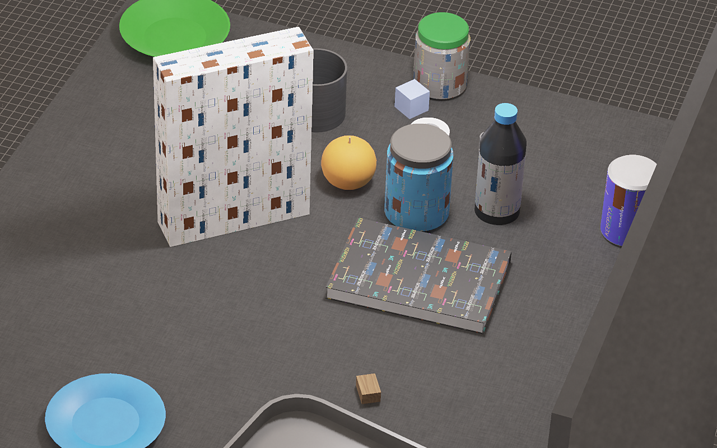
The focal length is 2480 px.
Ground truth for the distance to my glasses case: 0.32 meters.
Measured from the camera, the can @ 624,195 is 3.33 meters away.
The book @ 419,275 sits 3.3 meters from the camera.
